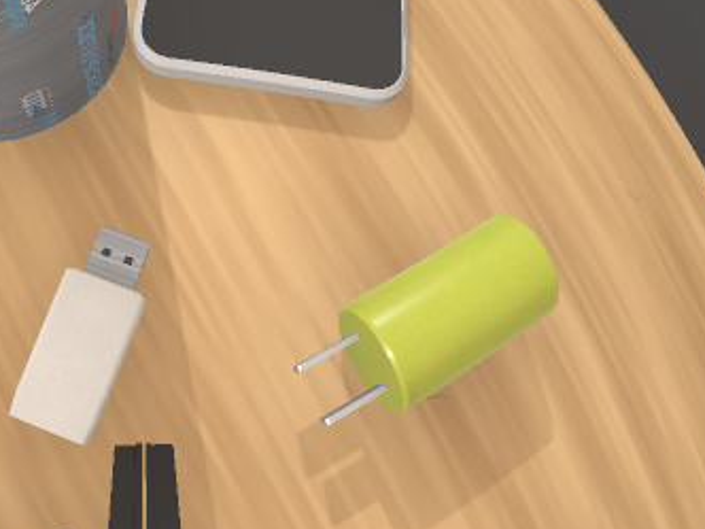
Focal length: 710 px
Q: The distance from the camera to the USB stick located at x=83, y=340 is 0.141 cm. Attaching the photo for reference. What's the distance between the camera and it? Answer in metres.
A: I think there's been a mix-up: it looks like 0.141m, not 0.141 cm.
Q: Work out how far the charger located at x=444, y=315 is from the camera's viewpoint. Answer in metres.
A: About 0.147m.
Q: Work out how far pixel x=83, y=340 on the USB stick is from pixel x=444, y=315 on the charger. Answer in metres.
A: About 0.076m.
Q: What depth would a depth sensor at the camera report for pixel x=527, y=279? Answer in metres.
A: About 0.154m.
